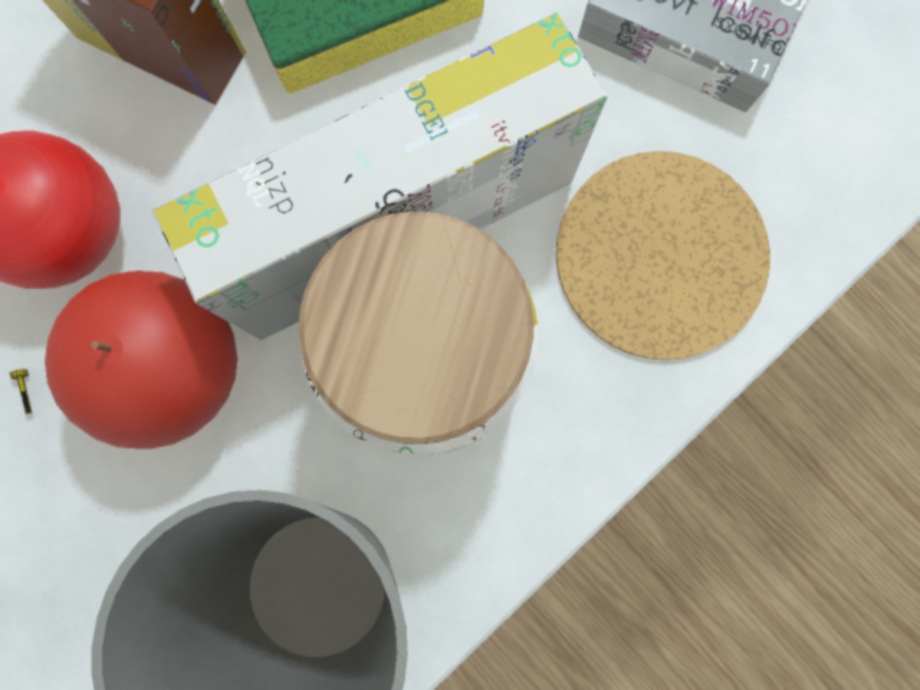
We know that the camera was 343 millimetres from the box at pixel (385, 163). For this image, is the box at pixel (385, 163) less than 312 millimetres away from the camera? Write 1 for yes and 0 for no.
0
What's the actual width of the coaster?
124 millimetres
